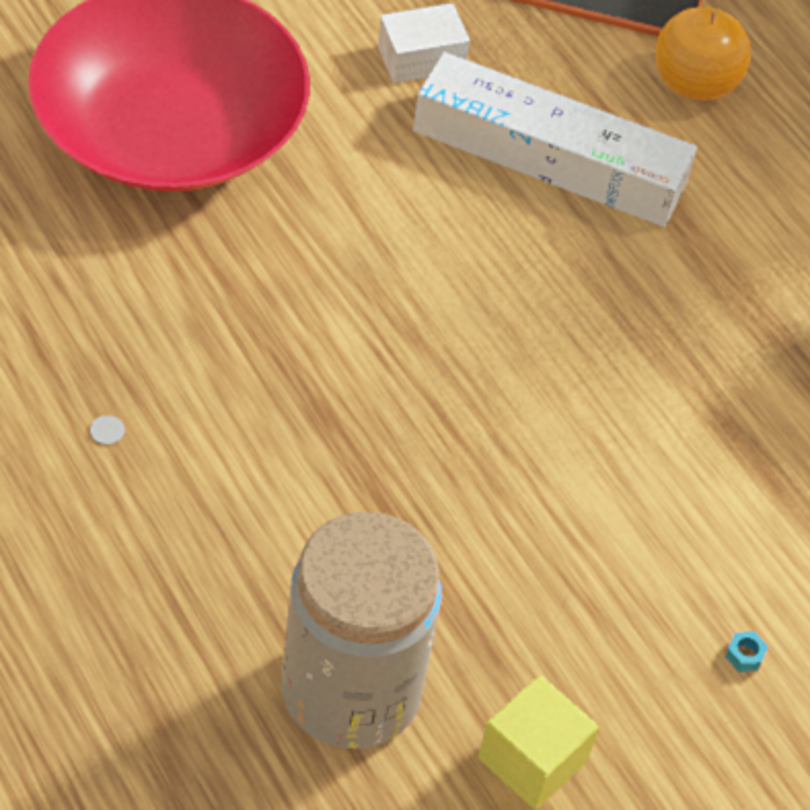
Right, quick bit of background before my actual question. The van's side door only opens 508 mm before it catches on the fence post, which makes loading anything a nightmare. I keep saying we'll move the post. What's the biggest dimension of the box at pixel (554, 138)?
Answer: It measures roughly 176 mm.
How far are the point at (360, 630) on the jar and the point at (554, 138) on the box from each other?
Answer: Around 436 mm.
